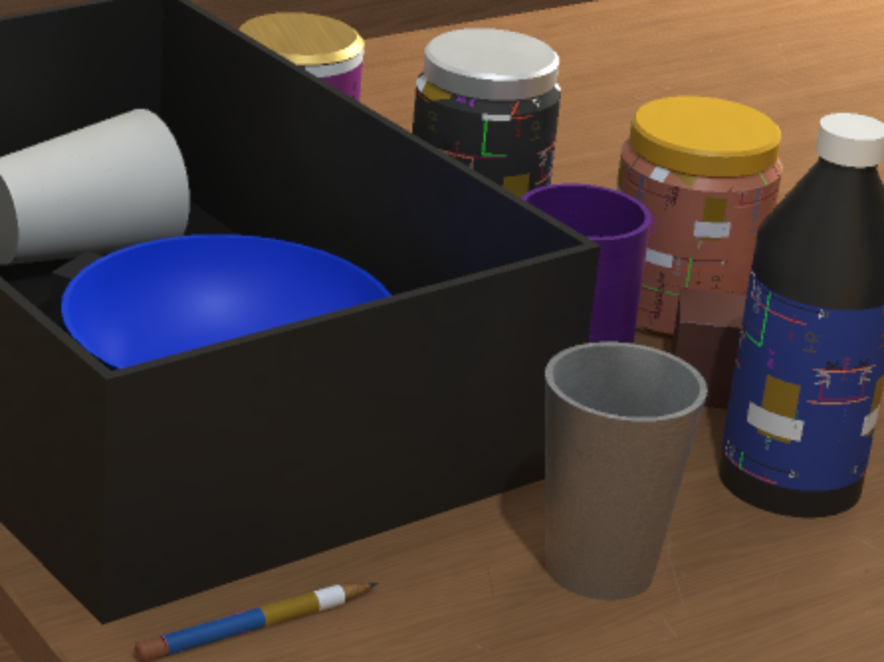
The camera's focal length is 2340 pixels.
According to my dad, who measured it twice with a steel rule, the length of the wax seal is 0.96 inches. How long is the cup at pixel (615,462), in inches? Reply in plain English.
It's about 4.4 inches long.
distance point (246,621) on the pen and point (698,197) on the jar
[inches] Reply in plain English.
My estimate is 14.5 inches.
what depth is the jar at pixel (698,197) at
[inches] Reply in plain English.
Estimated at 47.2 inches.
